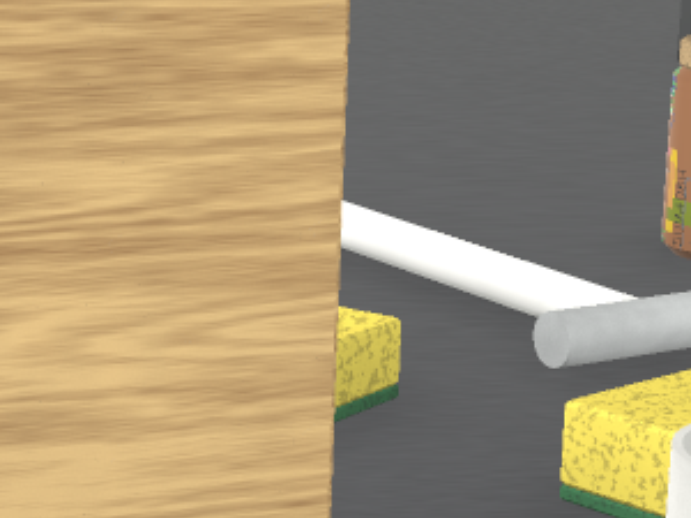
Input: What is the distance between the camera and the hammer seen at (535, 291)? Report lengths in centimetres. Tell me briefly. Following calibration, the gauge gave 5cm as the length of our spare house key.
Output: Estimated at 128.9 cm.
